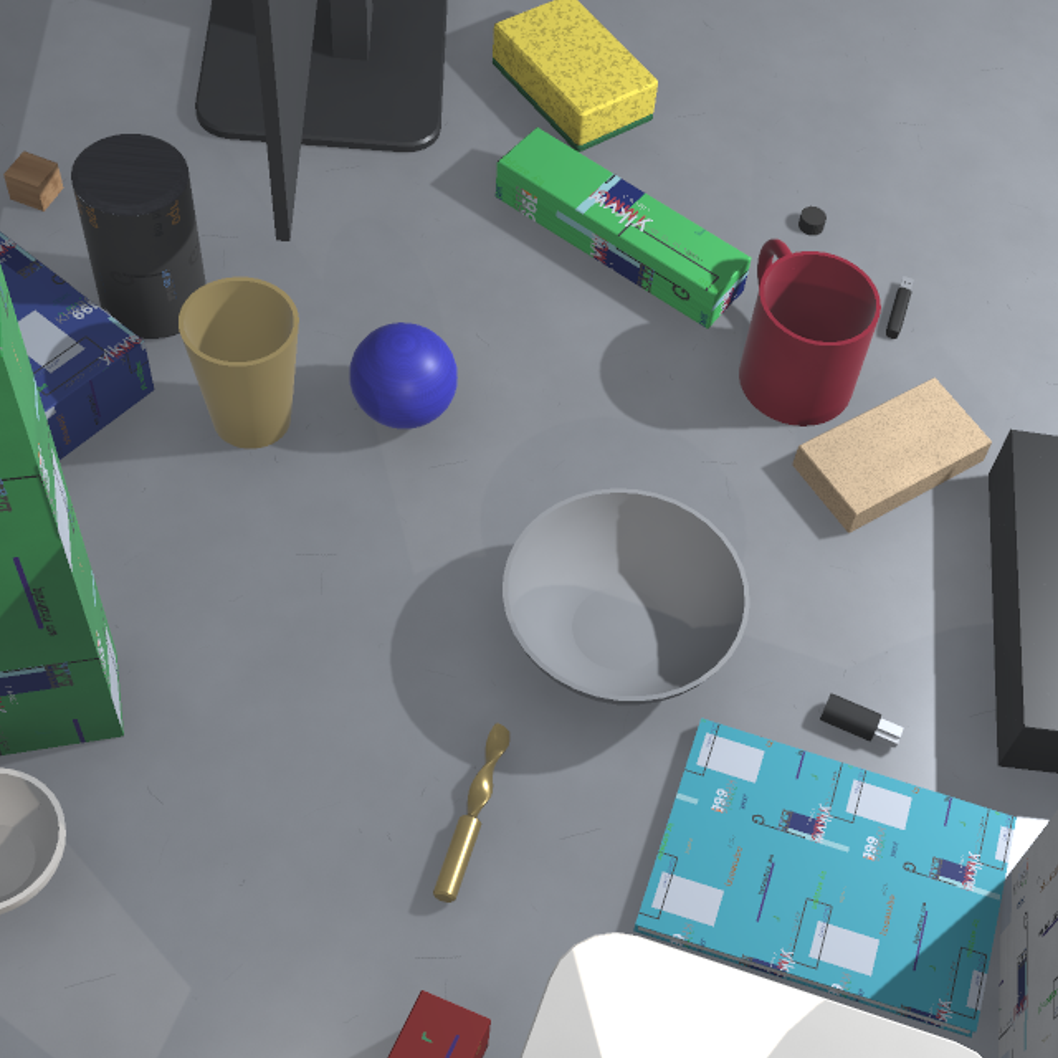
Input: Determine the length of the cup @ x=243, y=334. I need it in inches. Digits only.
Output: 4.1
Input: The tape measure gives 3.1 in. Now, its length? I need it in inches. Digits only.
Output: 3.1
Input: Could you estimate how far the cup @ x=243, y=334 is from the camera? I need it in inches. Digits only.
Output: 31
